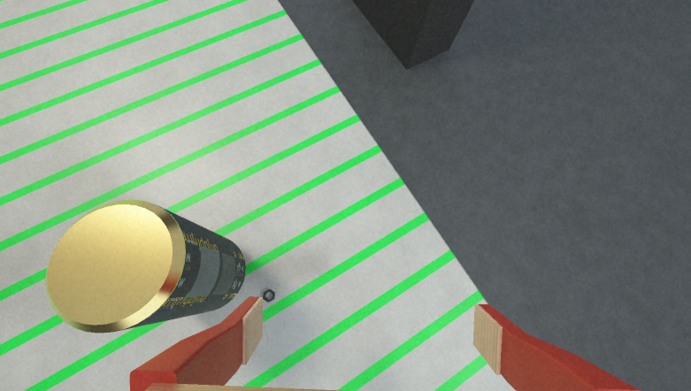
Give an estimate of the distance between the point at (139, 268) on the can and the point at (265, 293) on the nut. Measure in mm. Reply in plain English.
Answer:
The direct distance between the point at (139, 268) on the can and the point at (265, 293) on the nut works out to 124 mm.
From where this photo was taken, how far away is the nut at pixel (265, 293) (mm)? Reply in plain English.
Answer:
The depth of the nut at pixel (265, 293) is 246 mm.
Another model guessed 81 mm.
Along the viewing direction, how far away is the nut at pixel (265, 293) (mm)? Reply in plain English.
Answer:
In camera coordinates, the nut at pixel (265, 293) has a depth of 246 mm.
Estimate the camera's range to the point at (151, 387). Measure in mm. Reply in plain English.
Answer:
The depth of the point at (151, 387) is 79 mm.
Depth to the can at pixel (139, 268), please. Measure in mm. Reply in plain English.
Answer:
The camera is separated from the can at pixel (139, 268) by 137 mm.
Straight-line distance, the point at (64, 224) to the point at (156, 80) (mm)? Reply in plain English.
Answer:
Straight-line distance, the point at (64, 224) to the point at (156, 80): 171 mm.
